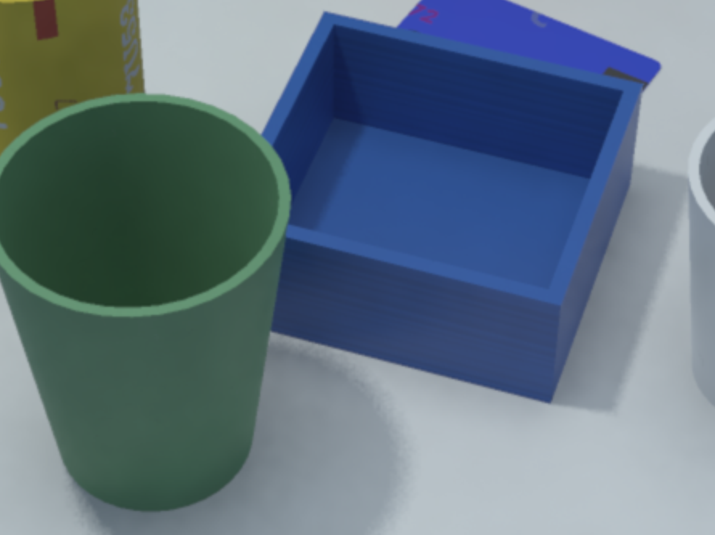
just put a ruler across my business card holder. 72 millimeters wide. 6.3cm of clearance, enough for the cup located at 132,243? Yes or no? no
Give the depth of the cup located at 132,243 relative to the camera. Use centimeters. About 71cm.
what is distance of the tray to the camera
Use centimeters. Maybe 78.7cm.
